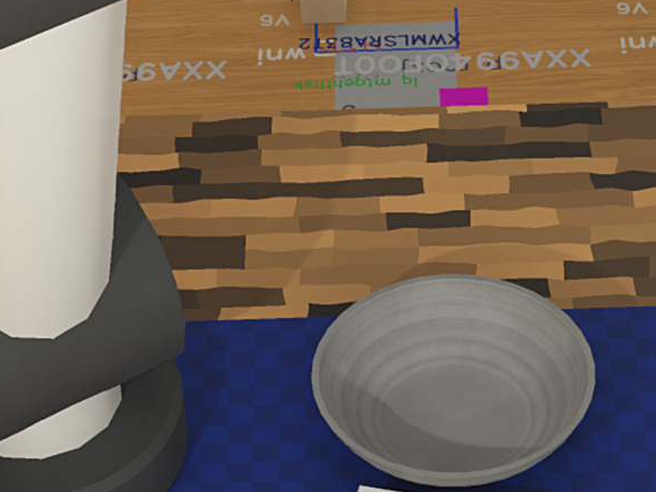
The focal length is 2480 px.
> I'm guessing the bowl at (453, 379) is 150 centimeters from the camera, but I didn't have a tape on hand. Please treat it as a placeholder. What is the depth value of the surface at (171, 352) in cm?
The depth is 106.2 centimeters.
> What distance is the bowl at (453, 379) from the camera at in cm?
113.9 centimeters.
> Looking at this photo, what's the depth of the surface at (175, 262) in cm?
121 centimeters.
